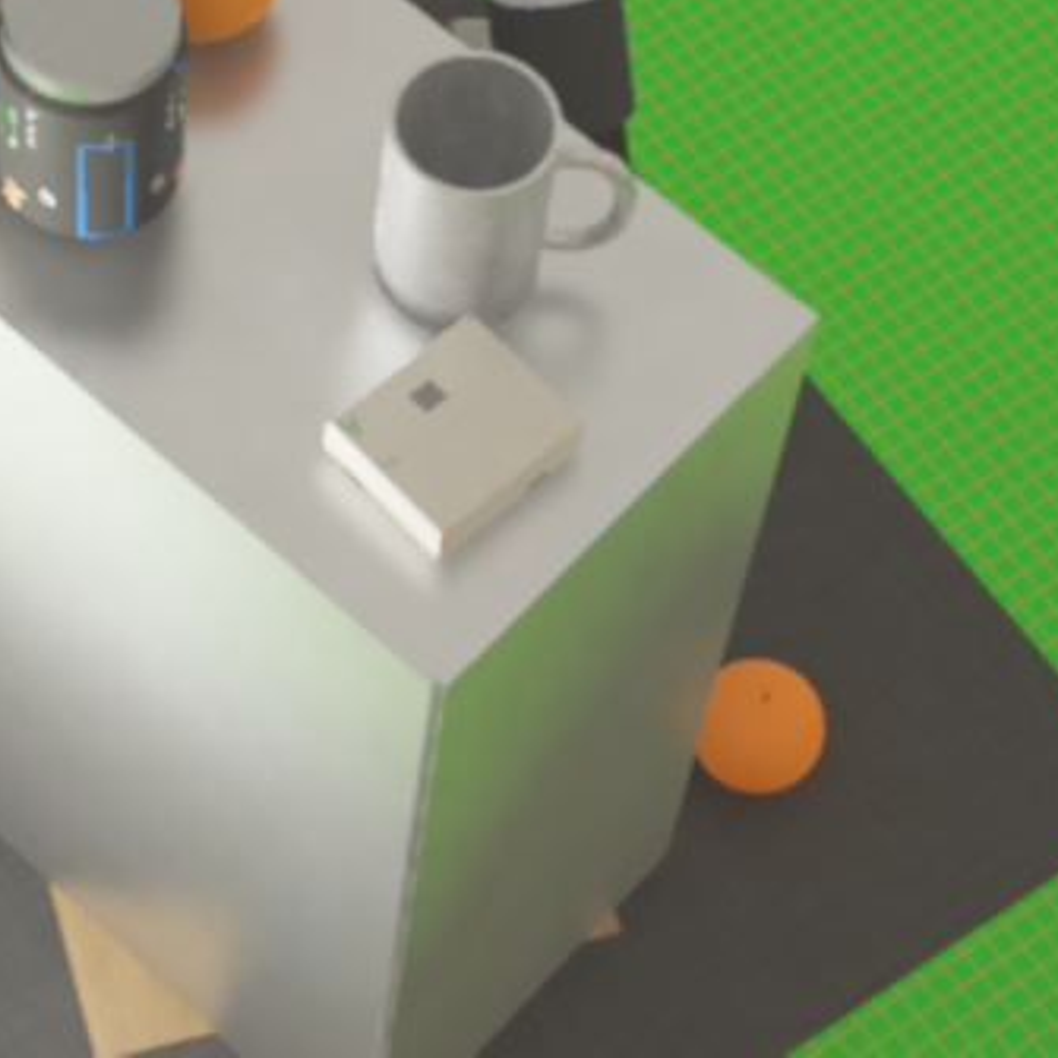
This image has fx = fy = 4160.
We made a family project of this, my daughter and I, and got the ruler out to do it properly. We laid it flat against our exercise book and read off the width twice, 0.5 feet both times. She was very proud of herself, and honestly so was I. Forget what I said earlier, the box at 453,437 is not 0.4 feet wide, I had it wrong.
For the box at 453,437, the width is 0.3 feet.
